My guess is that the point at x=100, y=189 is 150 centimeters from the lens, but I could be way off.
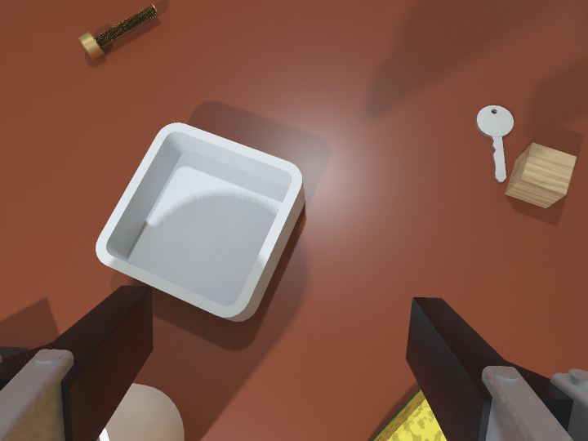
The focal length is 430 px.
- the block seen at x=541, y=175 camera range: 26 centimeters
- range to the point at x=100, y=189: 31 centimeters
